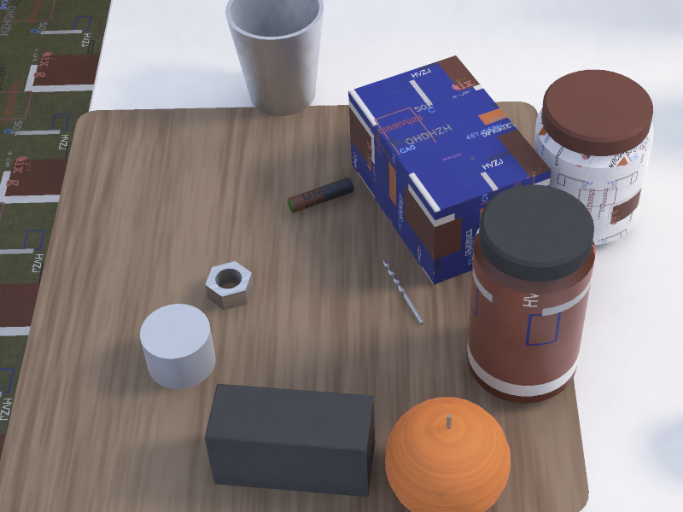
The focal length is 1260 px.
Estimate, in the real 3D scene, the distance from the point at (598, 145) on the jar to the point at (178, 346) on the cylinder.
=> 27 centimeters.
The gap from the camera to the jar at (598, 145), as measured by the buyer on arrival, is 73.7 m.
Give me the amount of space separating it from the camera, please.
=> That 73.7 m doesn't fit this picture. I'd estimate 73.7 centimeters.
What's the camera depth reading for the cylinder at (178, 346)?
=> 72.6 centimeters.
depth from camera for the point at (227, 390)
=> 68.3 centimeters.
